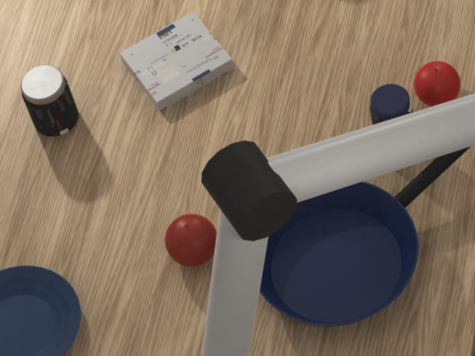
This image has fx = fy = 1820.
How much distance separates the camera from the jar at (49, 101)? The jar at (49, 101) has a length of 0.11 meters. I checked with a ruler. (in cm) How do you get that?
Physical size ≈ 11.0 cm (from the question)
Endpoints: (35, 67), (63, 133)
Size in pixels = √((63 − 35)² + (133 − 67)²) = 72 px
Distance from the camera = focal length × physical size / size in pixels = 1820 × 11.0 / 72 = 278.1 cm
